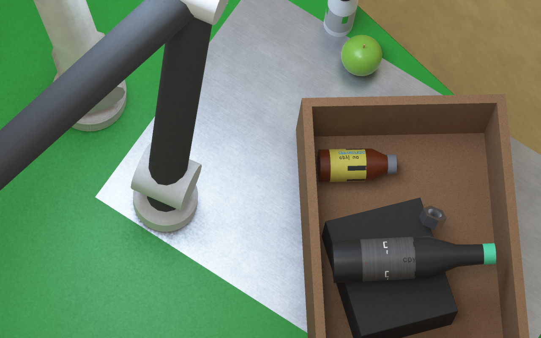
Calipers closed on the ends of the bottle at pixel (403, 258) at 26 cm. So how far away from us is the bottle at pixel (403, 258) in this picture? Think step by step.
True size = 26.0 cm (your figure)
Endpoints: (331, 262), (496, 253)
Size in pixels = √((496 - 331)² + (262 - 253)²) = 165 px
Focal length ≈ 2000 px
Depth = focal length × true size / size in pixels = 2000 × 26.0 / 165 = 315.2 cm
